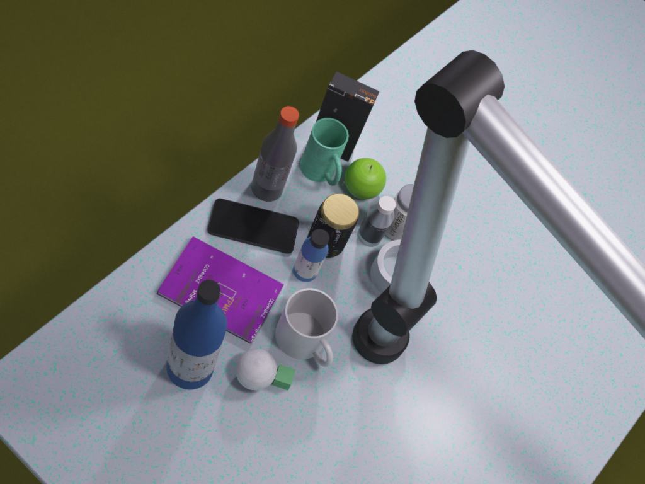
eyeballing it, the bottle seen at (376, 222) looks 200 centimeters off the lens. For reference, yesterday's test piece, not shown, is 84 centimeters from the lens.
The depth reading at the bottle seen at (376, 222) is 154.9 centimeters.
